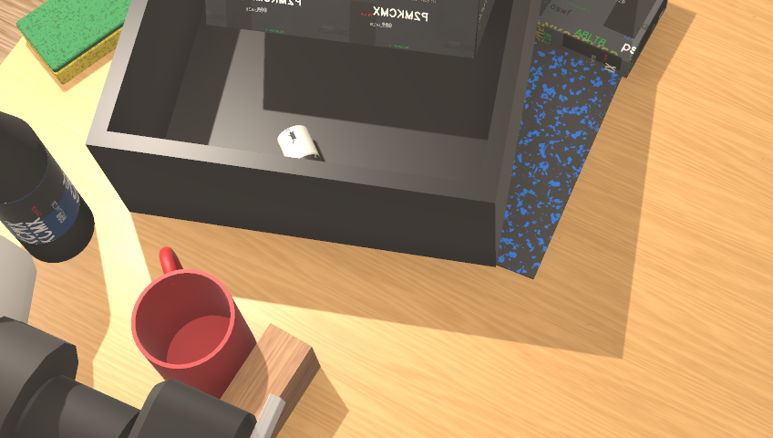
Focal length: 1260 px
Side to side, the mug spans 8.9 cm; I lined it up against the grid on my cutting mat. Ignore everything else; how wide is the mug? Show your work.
Real size = 8.9 cm (from the question)
There's nothing to calculate: the width is 8.9 cm.
